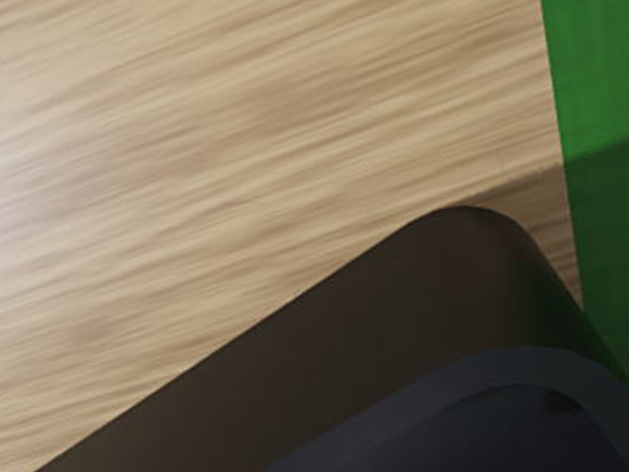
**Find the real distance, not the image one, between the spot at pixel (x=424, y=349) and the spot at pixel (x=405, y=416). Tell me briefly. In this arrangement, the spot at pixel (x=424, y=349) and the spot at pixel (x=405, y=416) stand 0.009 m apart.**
You said it's 0.009 m.

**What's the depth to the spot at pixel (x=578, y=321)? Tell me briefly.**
0.076 m from the camera.

